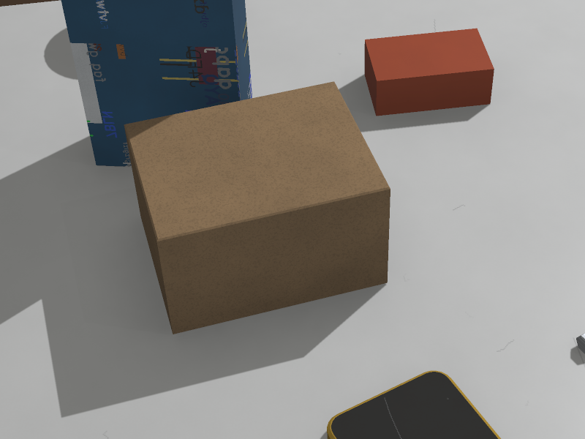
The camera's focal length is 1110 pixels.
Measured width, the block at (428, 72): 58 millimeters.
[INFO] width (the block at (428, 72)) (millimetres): 58
